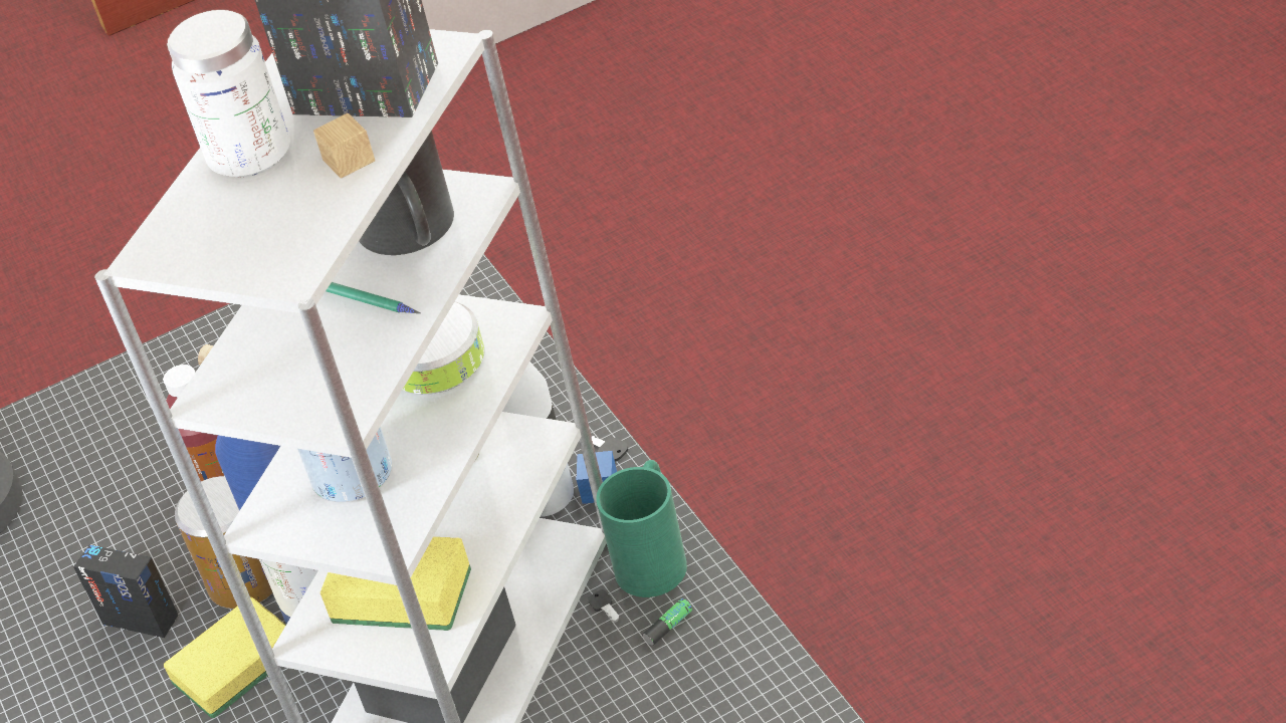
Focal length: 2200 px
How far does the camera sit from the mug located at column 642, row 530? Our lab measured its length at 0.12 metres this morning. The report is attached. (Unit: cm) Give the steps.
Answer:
True span = 12.0 cm (your figure)
Opposite edges: (627, 468), (658, 594)
Apparent span = √((658 − 627)² + (594 − 468)²) = 130 px
Distance from the camera = focal length × true span / apparent span = 2200 × 12.0 / 130 = 203.1 cm
